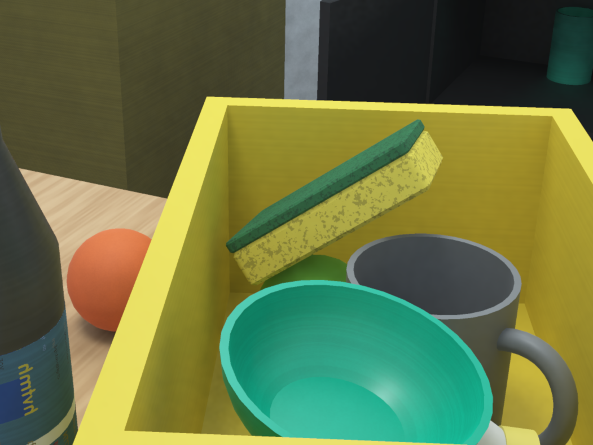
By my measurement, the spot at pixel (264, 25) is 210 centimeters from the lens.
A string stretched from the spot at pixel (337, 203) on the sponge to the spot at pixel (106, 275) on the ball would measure 16.5 centimeters.
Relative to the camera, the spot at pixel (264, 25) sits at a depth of 210 centimeters.
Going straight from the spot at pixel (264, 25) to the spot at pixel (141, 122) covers 53.3 centimeters.
